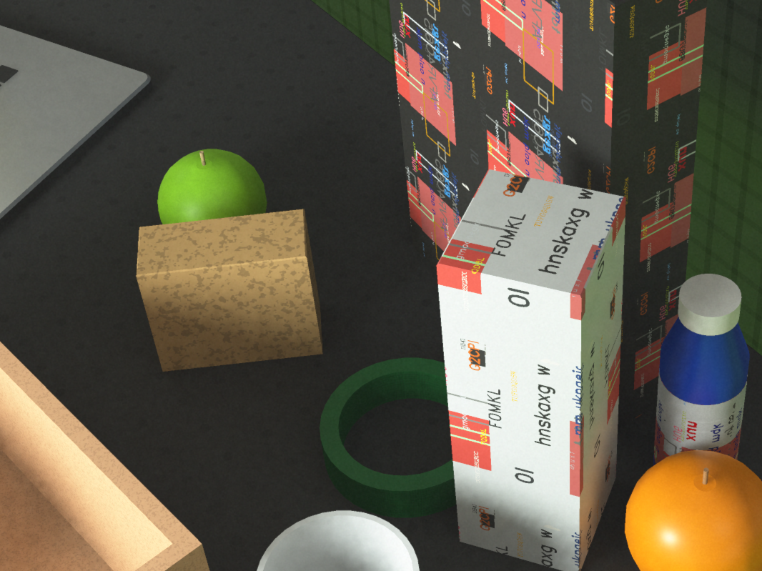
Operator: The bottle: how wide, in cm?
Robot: 4.4 centimeters.
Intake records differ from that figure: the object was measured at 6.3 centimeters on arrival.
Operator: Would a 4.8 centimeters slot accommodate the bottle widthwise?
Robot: No.
